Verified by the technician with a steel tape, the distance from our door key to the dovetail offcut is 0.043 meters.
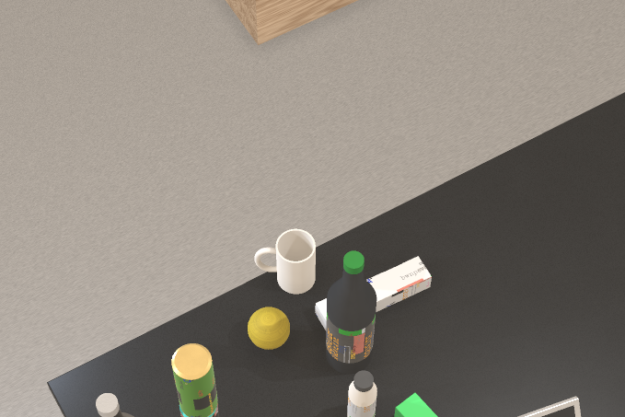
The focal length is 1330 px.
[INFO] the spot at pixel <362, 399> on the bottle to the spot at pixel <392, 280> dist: 0.26 meters
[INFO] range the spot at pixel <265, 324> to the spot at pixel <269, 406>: 0.13 meters
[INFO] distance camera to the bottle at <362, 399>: 2.02 meters
